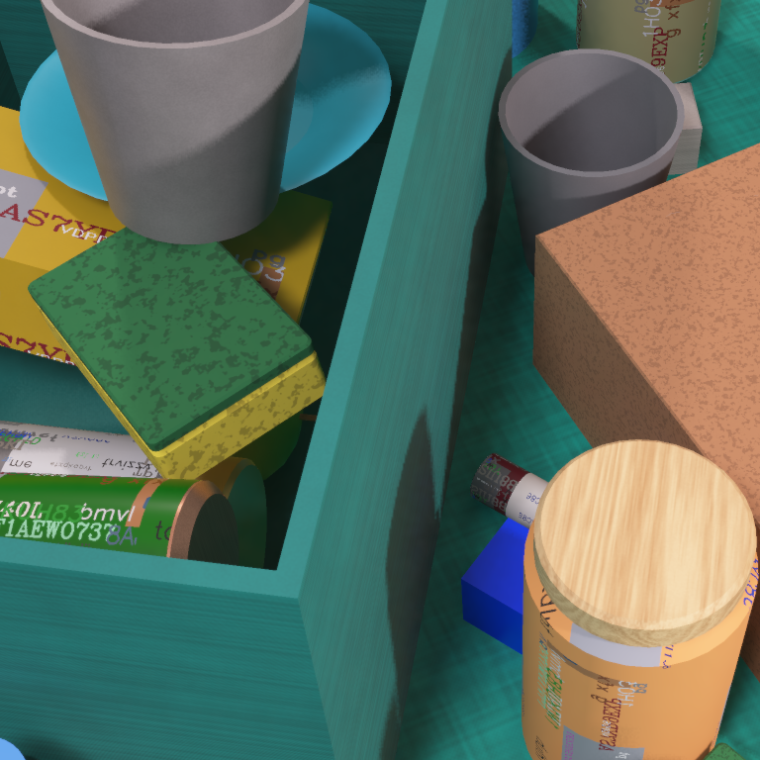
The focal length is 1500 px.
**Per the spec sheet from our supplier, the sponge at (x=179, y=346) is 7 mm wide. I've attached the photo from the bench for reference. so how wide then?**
About 7 cm, going by the photo. Is 7 mm a typo?

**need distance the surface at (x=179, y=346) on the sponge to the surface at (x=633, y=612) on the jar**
About 18 cm.

